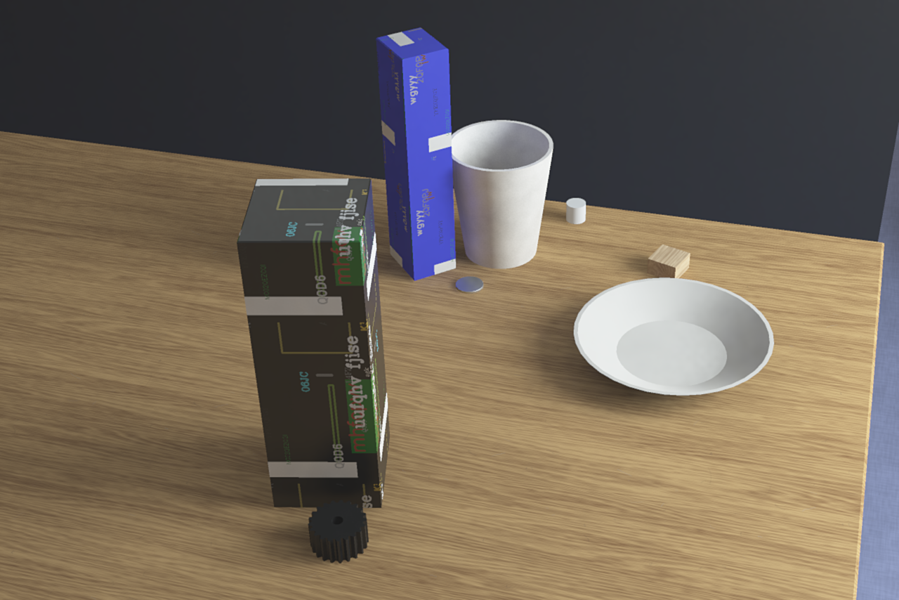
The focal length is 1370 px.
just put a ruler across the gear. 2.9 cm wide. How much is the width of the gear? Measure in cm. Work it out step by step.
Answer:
Actual span ~ 2.9 cm (from the question)
There's nothing to calculate: the width is 2.9 cm.
